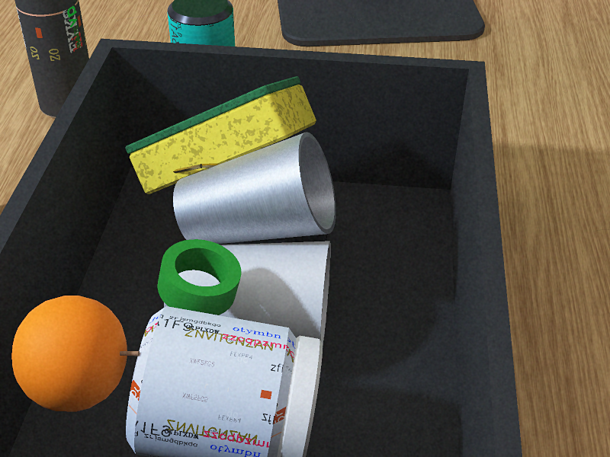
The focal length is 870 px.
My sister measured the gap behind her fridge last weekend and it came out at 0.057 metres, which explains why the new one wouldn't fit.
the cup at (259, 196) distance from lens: 0.543 metres
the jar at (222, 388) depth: 0.443 metres
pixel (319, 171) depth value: 0.592 metres
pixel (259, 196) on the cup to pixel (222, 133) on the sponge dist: 0.061 metres
